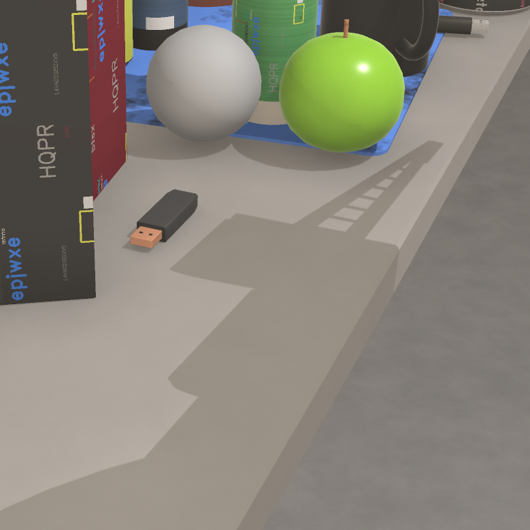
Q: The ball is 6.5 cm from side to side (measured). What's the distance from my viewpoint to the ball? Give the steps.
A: Physical span ≈ 6.5 cm (given)
Edge pixels: (146, 83), (260, 83)
Span in the image = 260 − 146 = 114 px
Focal length ≈ 1260 px
Distance from the camera = focal length × physical span / span in the image = 1260 × 6.5 / 114 = 71.8 cm
